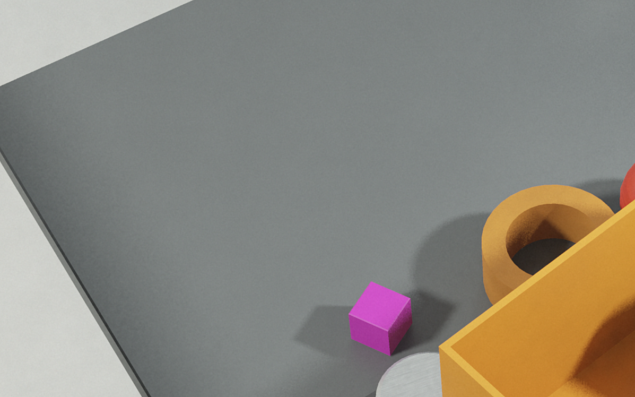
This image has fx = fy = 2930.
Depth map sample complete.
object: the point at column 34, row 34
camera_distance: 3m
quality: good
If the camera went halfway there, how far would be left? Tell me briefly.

That would be 1.5m.

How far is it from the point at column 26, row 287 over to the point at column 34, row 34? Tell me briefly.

The point at column 26, row 287 and the point at column 34, row 34 are 0.3m apart.

